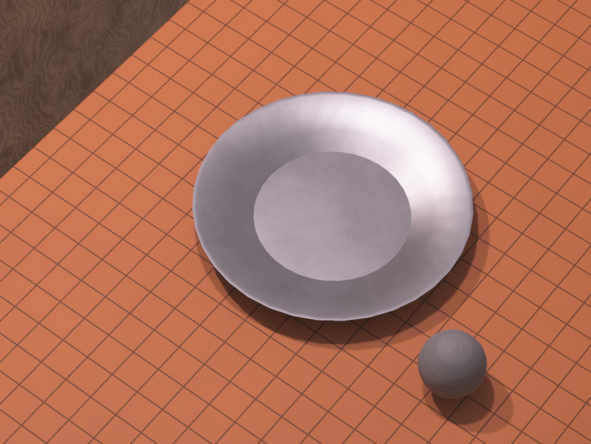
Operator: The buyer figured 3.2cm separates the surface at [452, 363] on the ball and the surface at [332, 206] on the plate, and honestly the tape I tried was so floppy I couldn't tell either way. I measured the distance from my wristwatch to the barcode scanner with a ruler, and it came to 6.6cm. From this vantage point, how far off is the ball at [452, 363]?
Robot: 118.5cm
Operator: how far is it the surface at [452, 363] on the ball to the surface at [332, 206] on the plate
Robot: 16.4cm
